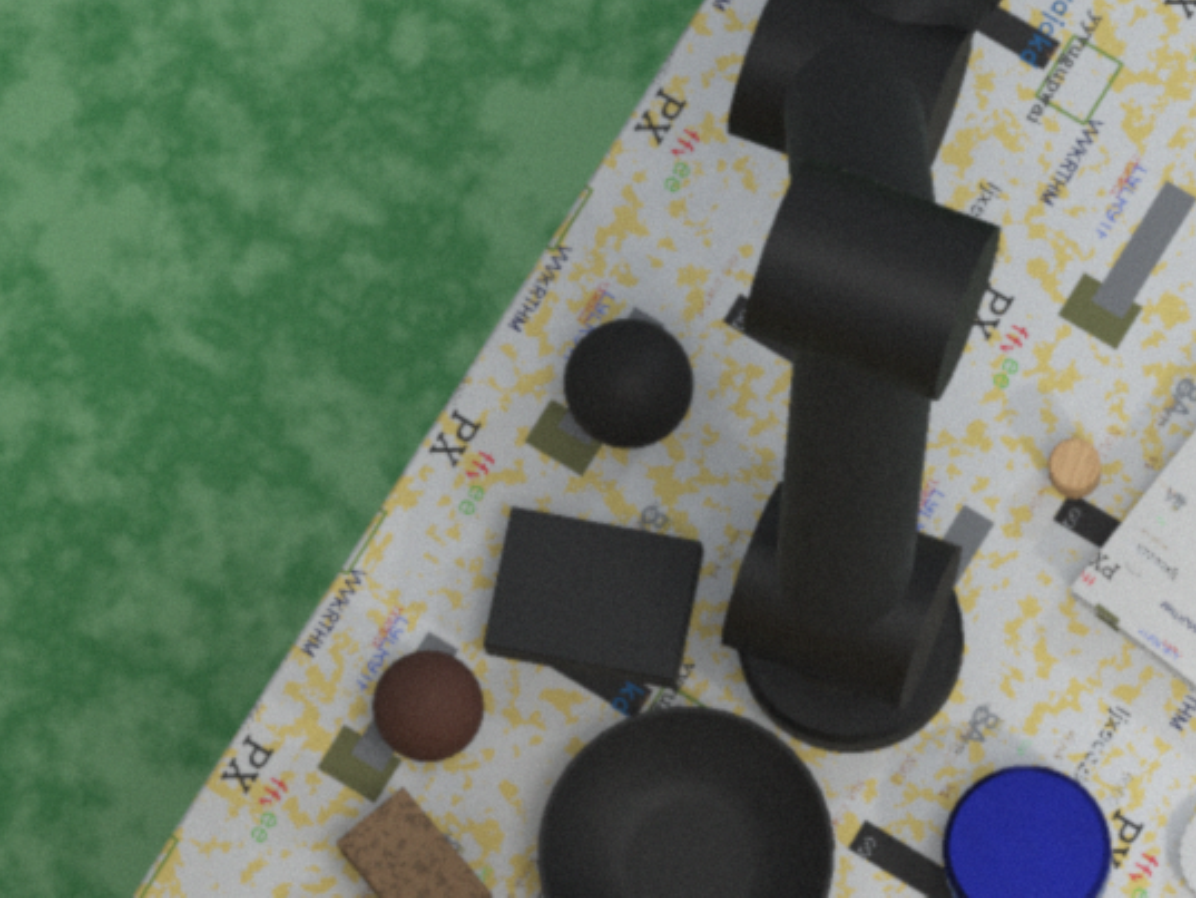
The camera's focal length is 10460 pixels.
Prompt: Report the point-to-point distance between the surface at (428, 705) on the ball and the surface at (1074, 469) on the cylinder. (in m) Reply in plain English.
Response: ~0.35 m

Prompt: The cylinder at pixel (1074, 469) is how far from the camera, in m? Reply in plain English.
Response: Close to 5.31 m.

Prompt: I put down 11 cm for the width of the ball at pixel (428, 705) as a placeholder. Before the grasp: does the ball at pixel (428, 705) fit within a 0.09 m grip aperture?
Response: yes

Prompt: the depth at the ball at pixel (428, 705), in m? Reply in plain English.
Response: 5.27 m or so.

